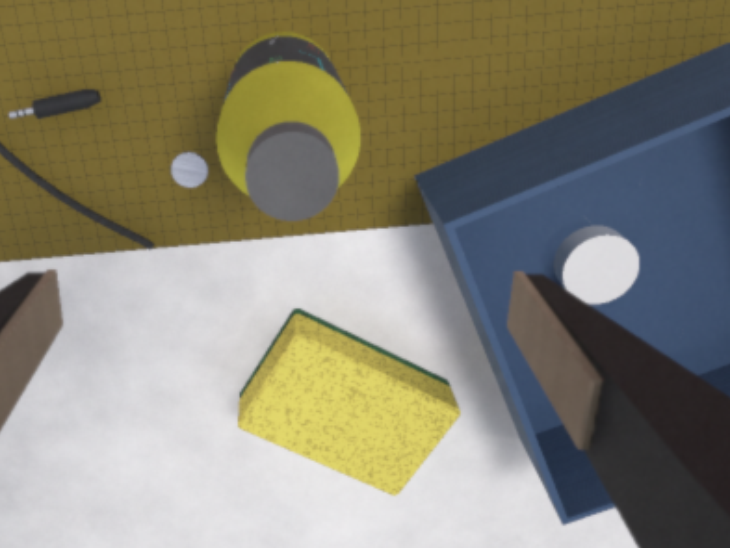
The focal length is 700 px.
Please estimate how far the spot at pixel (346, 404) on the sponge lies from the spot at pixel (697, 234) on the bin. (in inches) roughly 8.5 inches
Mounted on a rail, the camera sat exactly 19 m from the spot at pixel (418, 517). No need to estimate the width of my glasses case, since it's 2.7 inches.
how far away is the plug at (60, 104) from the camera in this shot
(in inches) It's roughly 12.8 inches from the lens.
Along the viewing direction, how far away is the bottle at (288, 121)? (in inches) Maybe 8.9 inches.
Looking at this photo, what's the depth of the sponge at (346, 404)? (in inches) I'd say 15.8 inches.
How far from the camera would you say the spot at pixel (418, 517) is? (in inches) About 19.2 inches, going by the photo. Is 19 m a typo?
